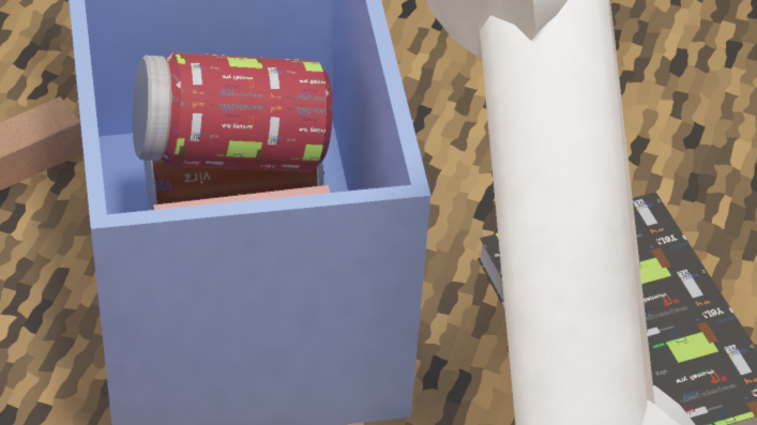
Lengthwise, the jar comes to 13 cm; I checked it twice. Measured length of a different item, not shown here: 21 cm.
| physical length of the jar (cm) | 13 |
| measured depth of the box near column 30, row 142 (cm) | 139 |
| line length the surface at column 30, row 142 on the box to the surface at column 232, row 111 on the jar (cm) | 23 |
